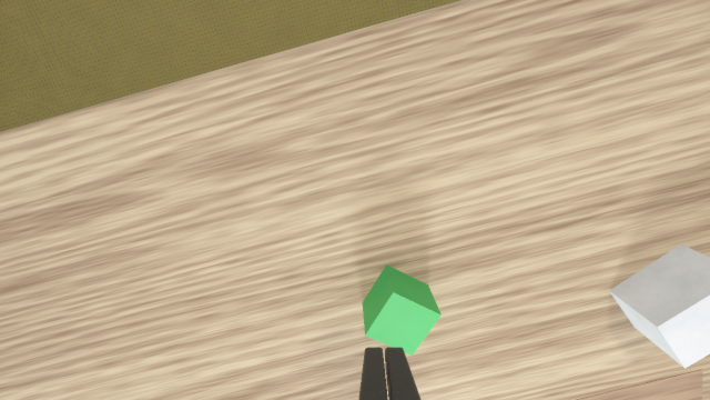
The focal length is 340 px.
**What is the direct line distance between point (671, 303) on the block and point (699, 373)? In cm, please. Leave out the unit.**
14.7

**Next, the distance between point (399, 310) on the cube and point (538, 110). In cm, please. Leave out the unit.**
17.7

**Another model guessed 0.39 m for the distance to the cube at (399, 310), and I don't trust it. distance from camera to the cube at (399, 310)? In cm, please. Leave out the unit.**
24.9

